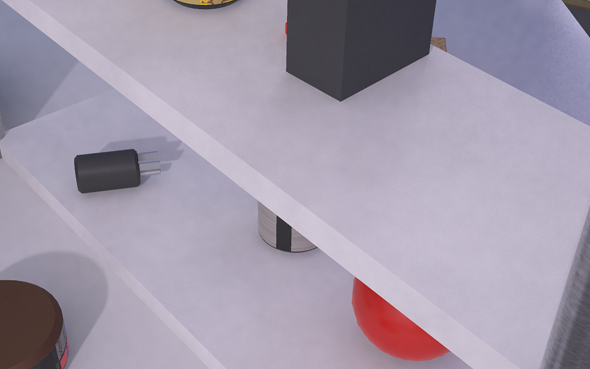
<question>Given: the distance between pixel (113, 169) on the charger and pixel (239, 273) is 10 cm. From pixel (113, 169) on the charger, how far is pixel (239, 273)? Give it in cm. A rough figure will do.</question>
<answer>10 cm.</answer>
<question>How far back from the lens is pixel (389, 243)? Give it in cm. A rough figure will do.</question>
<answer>28 cm.</answer>
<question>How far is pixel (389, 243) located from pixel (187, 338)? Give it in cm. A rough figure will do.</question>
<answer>18 cm.</answer>
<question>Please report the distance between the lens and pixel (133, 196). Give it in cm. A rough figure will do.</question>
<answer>50 cm.</answer>
